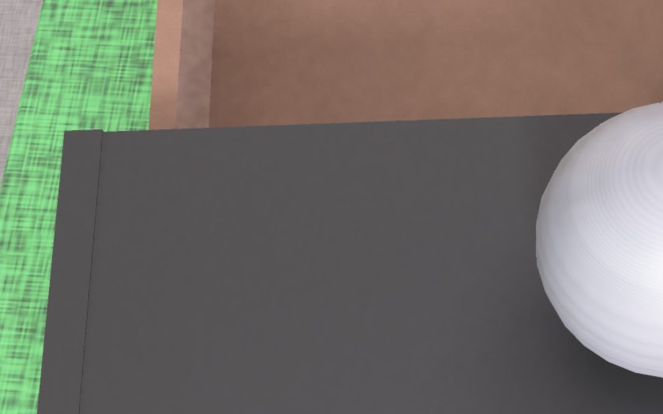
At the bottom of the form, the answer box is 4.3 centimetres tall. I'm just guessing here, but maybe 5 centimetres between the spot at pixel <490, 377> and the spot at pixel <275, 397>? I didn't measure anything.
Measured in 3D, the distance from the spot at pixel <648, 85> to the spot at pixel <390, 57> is 8.8 centimetres.
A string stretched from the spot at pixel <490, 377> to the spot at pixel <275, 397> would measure 5.5 centimetres.
